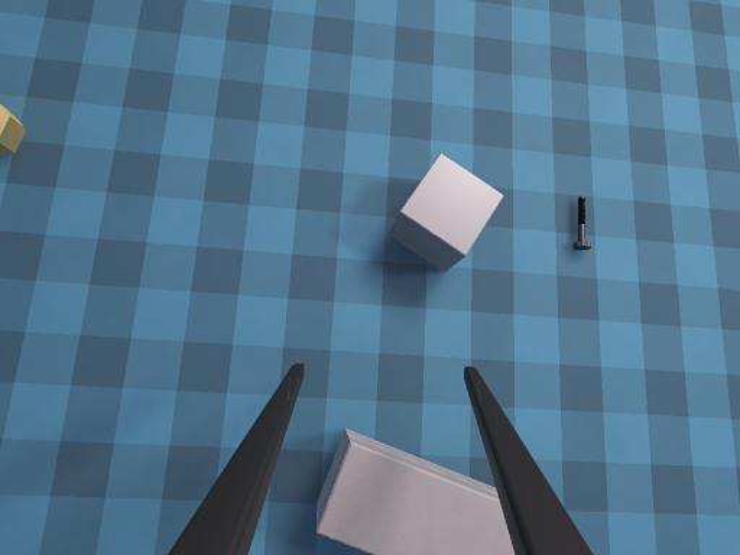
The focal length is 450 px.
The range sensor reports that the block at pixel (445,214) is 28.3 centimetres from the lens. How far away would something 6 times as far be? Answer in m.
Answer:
1.698m.
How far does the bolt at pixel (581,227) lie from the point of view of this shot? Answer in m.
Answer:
Approximately 0.338m.
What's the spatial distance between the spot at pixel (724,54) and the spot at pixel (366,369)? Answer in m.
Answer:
Approximately 0.42m.
